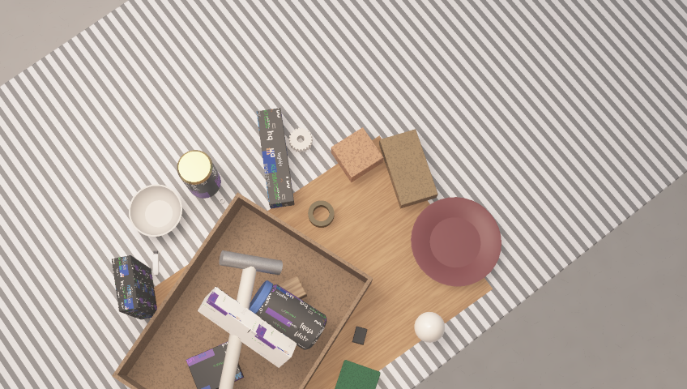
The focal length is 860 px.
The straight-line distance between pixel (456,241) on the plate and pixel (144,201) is 2 feet.
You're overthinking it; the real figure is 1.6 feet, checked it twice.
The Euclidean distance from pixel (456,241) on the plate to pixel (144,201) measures 1.6 feet.
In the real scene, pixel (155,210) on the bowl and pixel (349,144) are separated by 1 foot, point to point.
